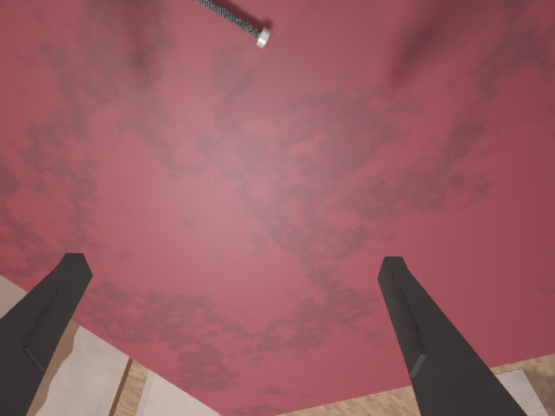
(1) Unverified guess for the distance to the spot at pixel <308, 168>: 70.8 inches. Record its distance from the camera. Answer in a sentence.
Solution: I'd say 7.3 inches.
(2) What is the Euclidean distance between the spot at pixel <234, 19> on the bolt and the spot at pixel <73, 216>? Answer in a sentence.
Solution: I'd say 6 inches.
